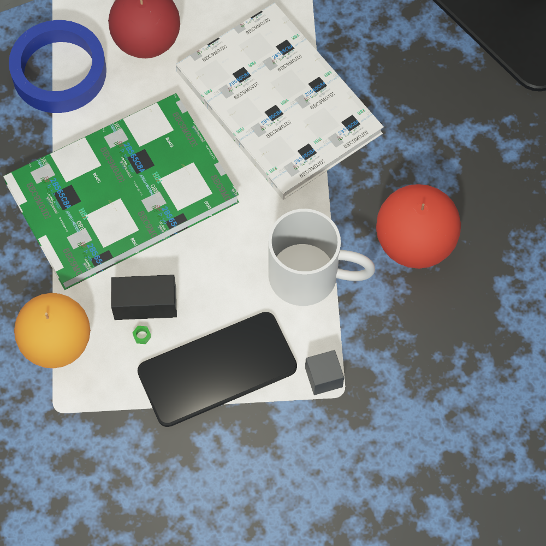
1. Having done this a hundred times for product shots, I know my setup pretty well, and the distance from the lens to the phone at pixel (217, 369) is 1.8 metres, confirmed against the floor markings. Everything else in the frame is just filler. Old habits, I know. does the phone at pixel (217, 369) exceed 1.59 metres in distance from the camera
yes
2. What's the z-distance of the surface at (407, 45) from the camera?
2 metres
